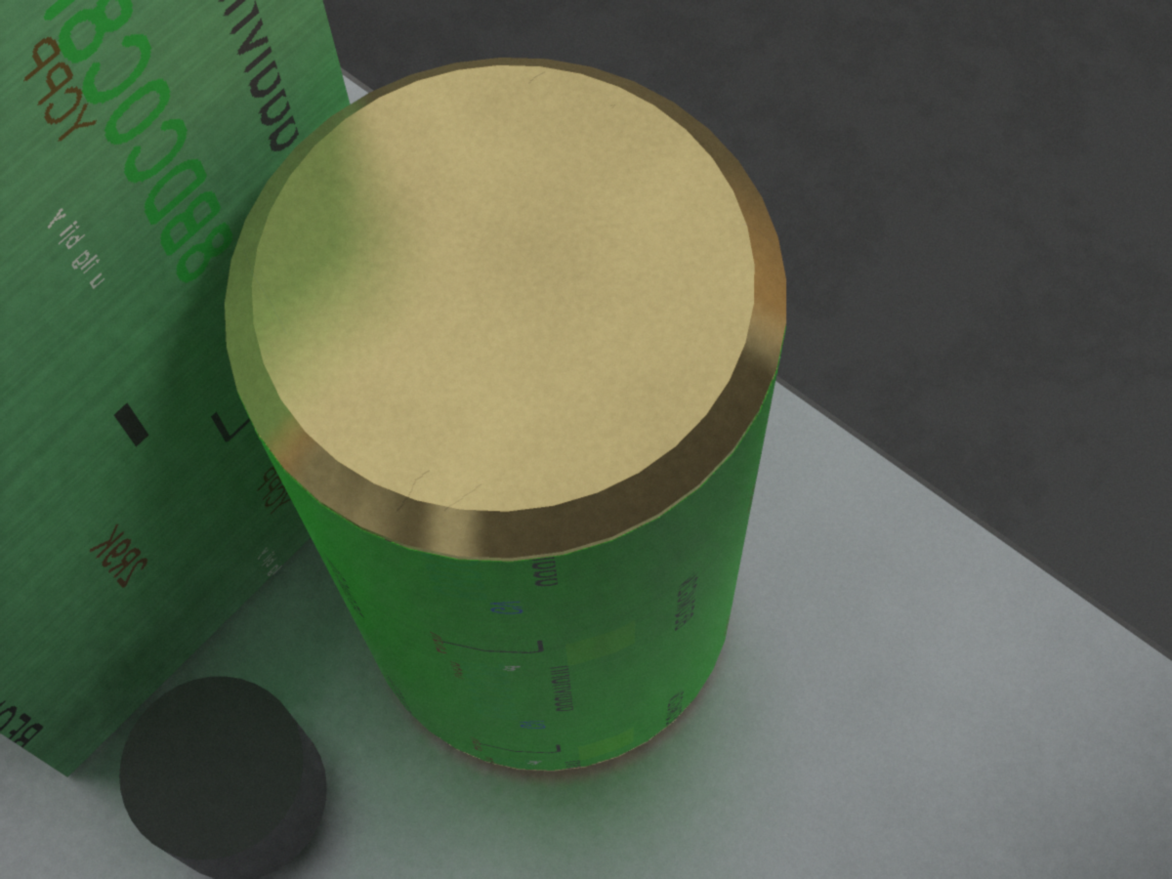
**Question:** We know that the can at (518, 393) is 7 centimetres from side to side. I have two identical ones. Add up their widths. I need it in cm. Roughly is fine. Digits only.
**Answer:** 14

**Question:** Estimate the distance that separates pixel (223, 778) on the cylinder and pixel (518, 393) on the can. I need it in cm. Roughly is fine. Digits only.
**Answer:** 12

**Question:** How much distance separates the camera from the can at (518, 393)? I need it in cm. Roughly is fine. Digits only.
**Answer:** 20

